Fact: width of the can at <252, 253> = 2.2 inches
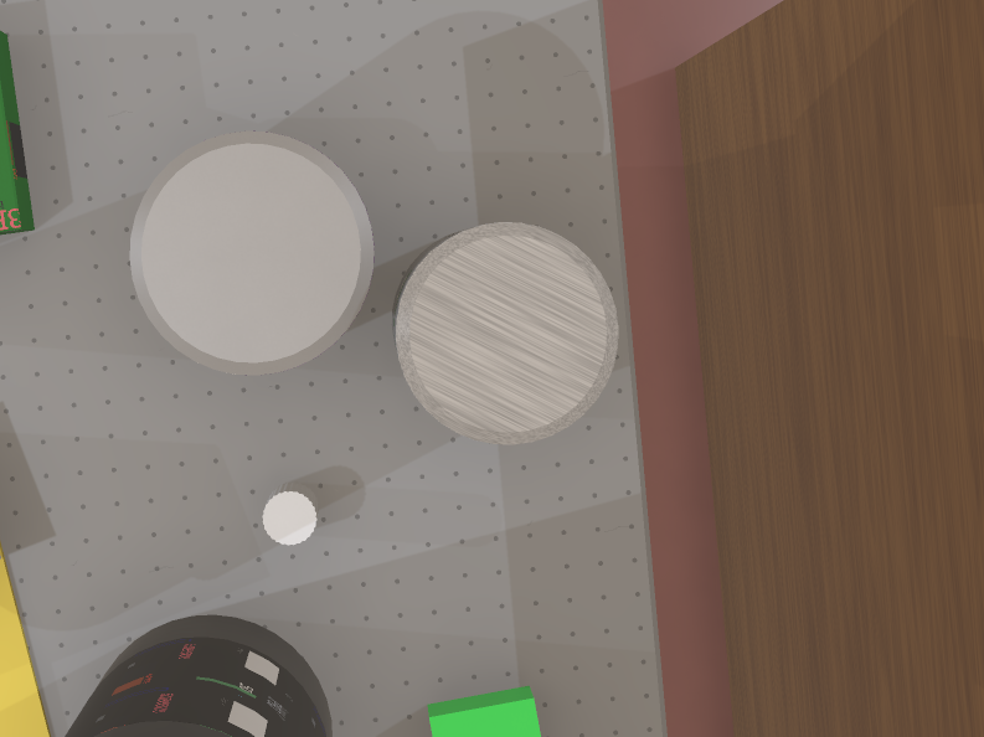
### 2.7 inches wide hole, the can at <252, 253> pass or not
yep

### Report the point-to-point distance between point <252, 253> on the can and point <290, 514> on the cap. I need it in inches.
approx. 3.7 inches

